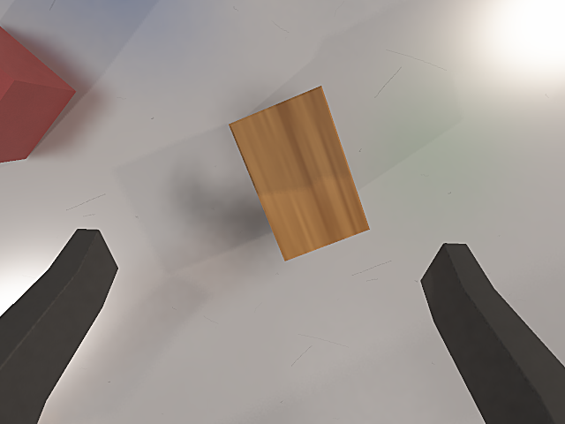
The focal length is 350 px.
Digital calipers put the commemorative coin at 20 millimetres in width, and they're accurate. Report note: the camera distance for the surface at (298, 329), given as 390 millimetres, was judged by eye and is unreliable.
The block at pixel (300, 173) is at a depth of 137 millimetres.
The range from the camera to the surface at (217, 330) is 210 millimetres.
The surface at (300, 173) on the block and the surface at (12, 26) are 160 millimetres apart.
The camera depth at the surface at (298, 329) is 213 millimetres.
